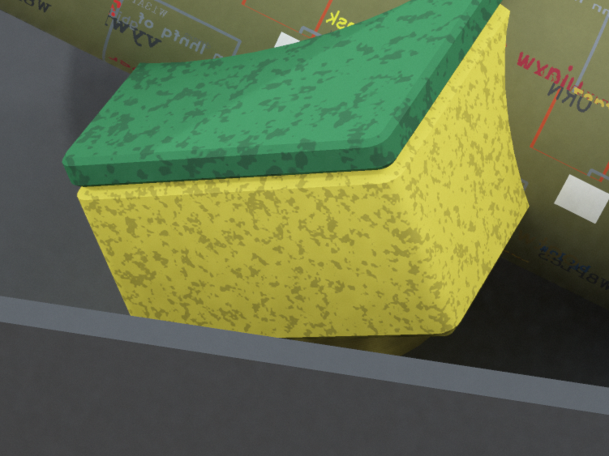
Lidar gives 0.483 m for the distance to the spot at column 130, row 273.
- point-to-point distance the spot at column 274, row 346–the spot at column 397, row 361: 0.019 m.
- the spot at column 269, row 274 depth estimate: 0.469 m.
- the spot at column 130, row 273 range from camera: 0.483 m.
